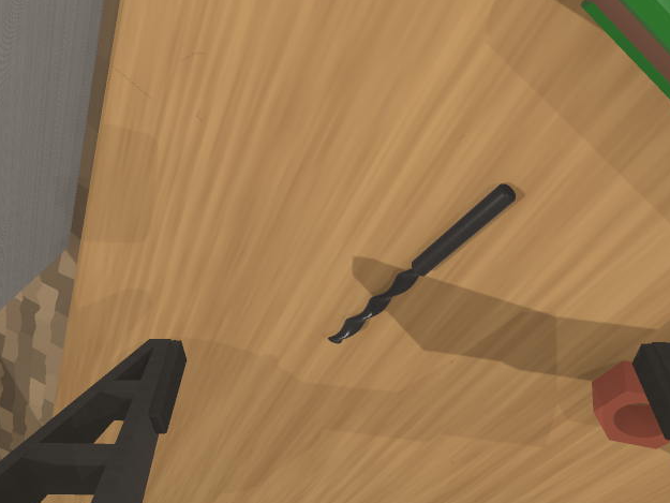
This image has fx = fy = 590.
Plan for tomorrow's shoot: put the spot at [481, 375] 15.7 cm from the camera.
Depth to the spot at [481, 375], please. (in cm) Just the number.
16.6

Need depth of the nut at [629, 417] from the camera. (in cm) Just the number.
15.3

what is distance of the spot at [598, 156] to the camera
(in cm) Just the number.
11.9

